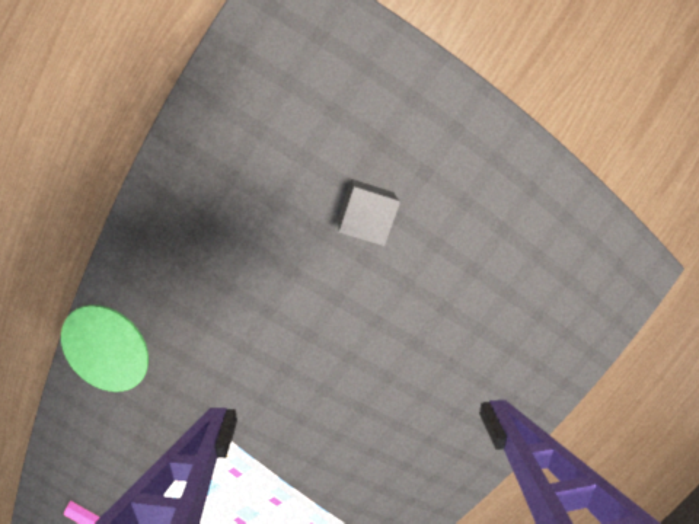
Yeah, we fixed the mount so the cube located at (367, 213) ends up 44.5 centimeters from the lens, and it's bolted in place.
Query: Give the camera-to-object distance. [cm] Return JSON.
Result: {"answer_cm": 44.5}
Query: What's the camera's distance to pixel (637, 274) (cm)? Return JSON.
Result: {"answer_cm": 53.7}
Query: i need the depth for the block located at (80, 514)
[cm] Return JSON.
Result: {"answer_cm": 62.3}
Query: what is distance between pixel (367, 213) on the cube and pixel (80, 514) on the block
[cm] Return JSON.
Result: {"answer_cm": 68.9}
